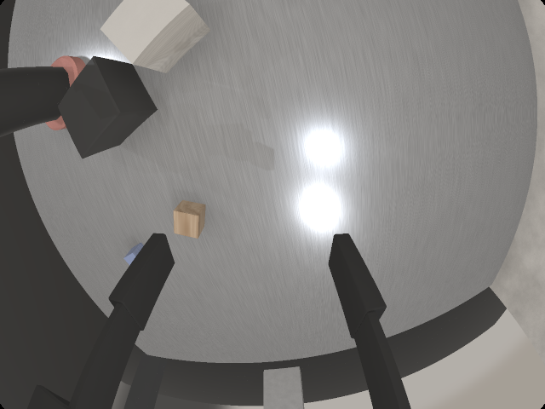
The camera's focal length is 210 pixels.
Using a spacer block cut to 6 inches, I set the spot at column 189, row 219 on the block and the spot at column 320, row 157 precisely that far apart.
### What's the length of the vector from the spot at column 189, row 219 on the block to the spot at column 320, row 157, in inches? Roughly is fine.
6 inches

